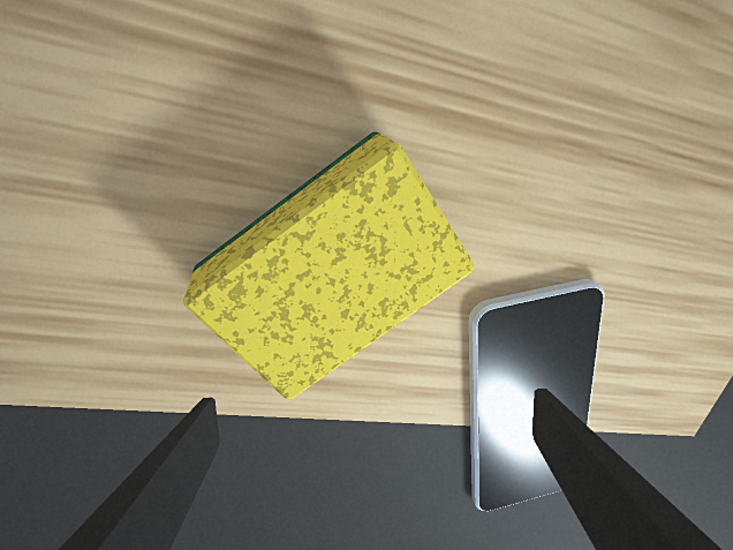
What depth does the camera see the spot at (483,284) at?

22.8 centimetres

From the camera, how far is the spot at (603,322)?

25.5 centimetres

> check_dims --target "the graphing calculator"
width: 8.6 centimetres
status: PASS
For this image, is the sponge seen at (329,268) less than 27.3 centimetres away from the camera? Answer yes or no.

Yes

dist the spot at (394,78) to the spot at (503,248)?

9.4 centimetres

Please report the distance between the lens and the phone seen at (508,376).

24.6 centimetres

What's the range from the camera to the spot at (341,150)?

18.6 centimetres

